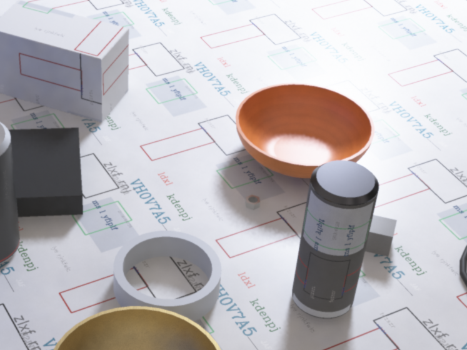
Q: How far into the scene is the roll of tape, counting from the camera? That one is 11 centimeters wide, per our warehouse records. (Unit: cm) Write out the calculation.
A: Physical span ≈ 11.0 cm (from the question)
Endpoints: (113, 262), (219, 282)
Span in the image = sqrt((219 - 113)^2 + (282 - 262)^2) = 108 px
Focal length ≈ 1030 px
Distance = focal length * physical span / span in the image = 1030 * 11.0 / 108 = 104.9 cm
